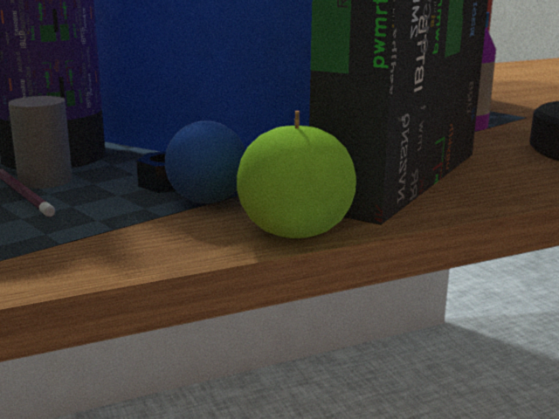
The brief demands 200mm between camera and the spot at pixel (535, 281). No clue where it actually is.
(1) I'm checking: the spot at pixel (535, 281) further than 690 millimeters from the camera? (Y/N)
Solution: Y
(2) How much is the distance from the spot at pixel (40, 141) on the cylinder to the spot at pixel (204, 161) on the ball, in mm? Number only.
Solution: 136
